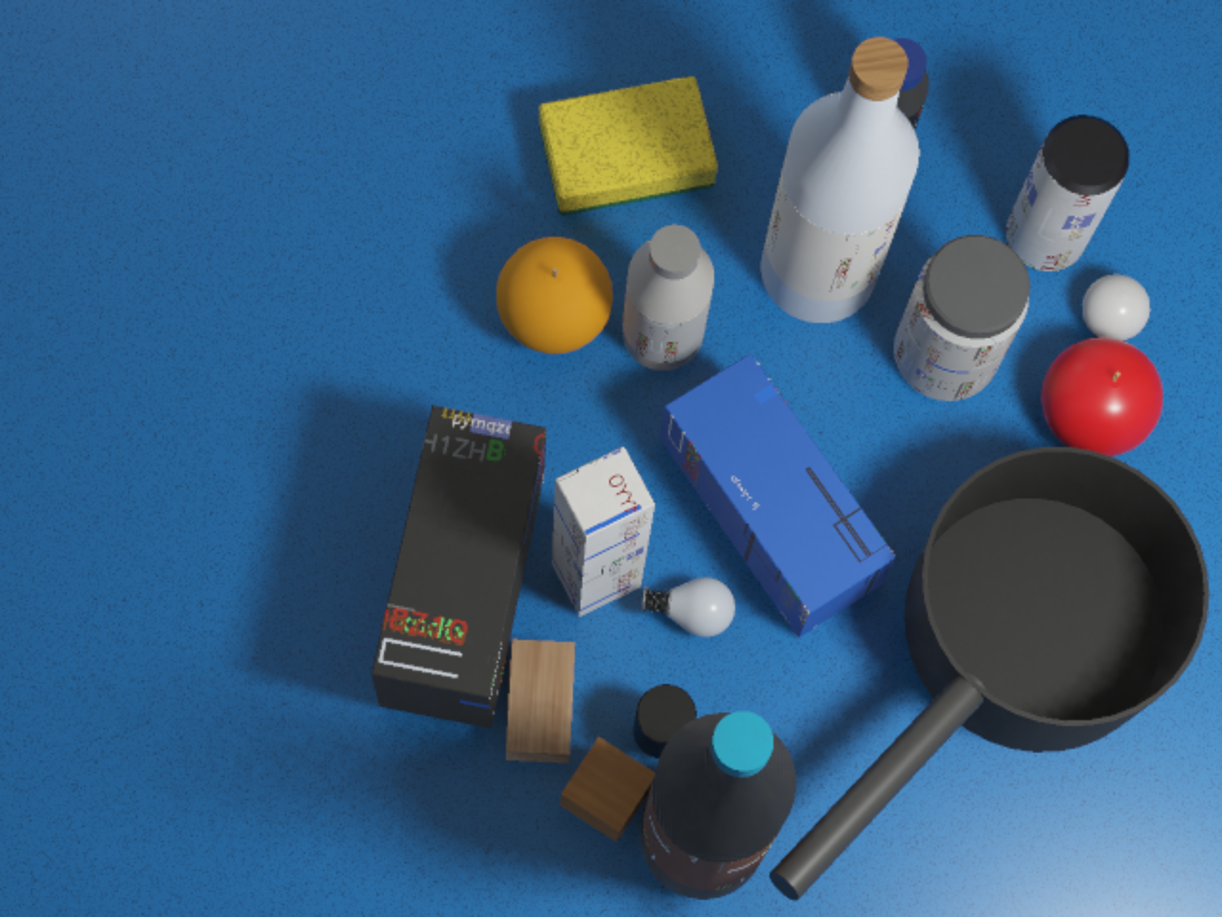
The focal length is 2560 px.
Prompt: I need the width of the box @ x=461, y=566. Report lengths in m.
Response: 0.07

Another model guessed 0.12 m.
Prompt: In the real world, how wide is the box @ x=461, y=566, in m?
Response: 0.07

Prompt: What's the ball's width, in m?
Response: 0.04

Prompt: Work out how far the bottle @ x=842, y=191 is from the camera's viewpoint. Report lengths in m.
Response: 1.47

